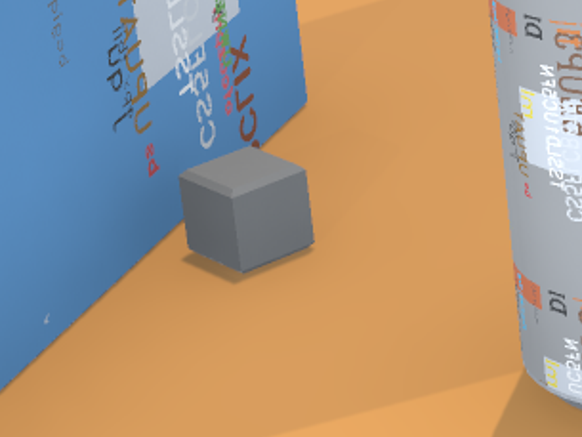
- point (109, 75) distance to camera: 67 cm
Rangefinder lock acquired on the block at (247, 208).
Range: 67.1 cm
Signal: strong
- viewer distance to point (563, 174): 58 cm
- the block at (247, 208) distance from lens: 67.1 cm
